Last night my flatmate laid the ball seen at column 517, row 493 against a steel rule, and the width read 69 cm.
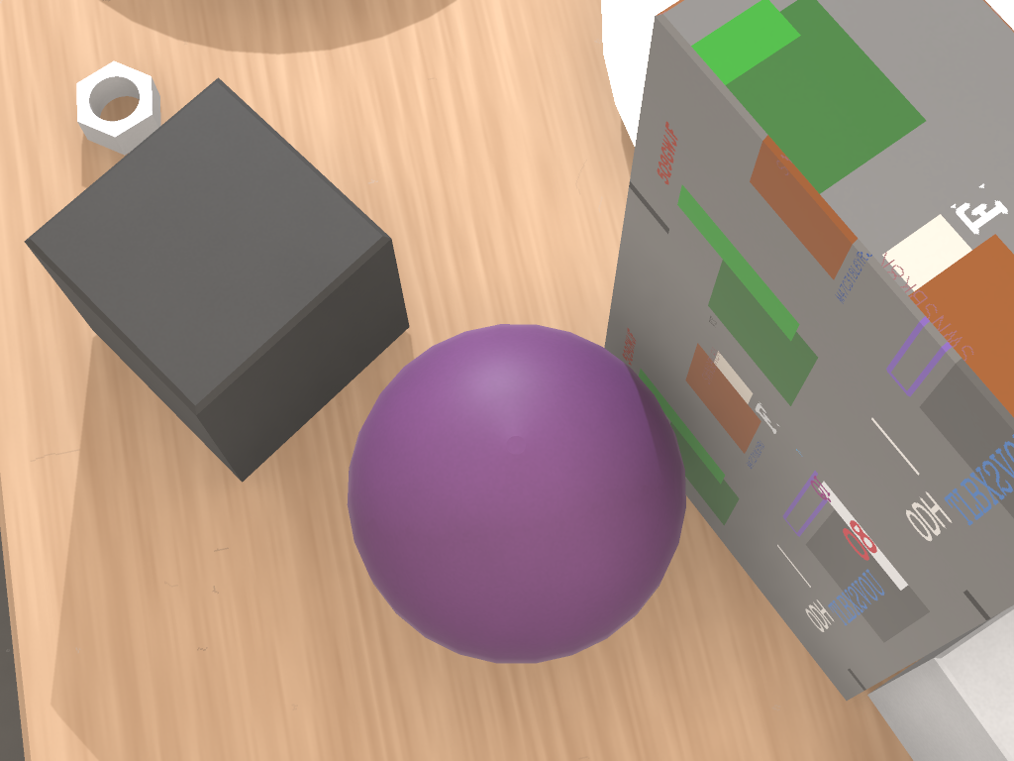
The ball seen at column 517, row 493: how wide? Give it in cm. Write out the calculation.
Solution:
69 cm can't be right, so I'll go by the picture.
Distance ≈ 30.7 cm
Edge pixels: (366, 418), (666, 568)
Size in pixels = √((666 - 366)² + (568 - 418)²) = 335 px
Focal length ≈ 1490 px
True size = distance · size in pixels / focal length = 30.7 · 335 / 1490 = 6.9 cm
